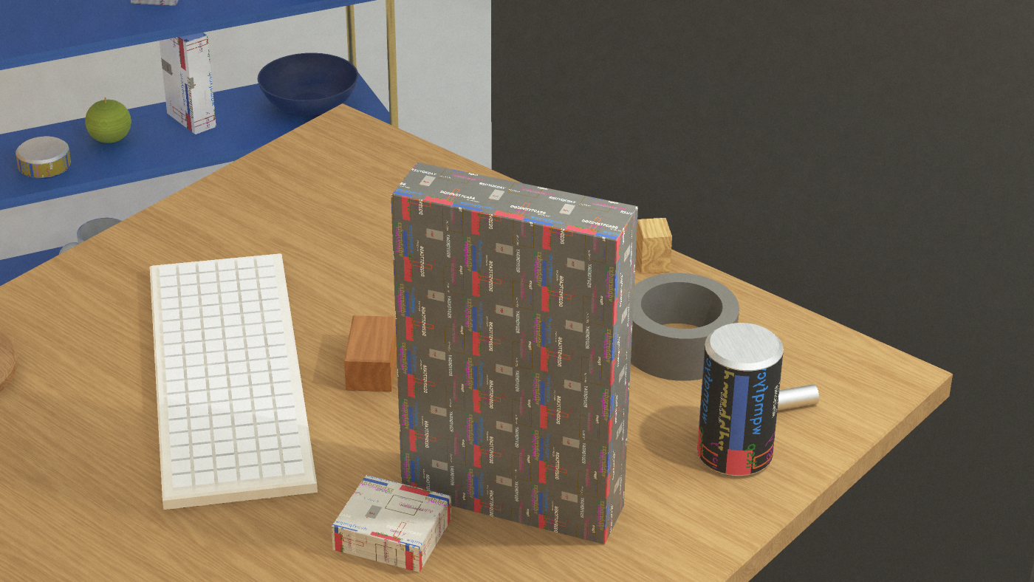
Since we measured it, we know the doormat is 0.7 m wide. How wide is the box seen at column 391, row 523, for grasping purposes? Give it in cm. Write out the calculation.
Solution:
Depth ≈ 163.8 cm
Edge pixels: (342, 510), (441, 535)
Size in pixels = √((441 − 342)² + (535 − 510)²) = 102 px
Focal length ≈ 1990 px
Physical size = depth × size in pixels / focal length = 163.8 × 102 / 1990 = 8.4 cm
